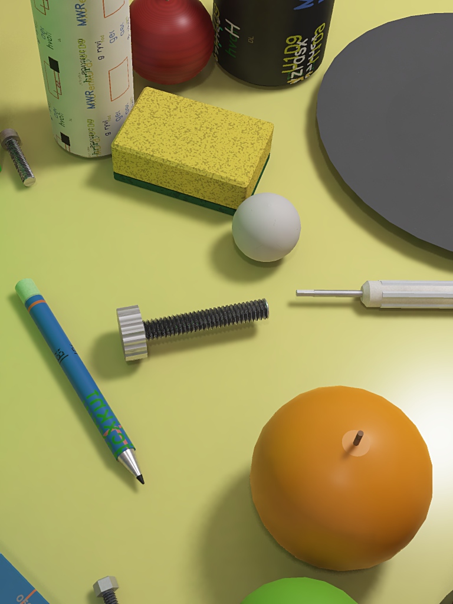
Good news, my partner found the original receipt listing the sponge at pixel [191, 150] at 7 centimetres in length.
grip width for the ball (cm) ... 3
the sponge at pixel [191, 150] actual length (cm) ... 7
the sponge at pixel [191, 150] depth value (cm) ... 38
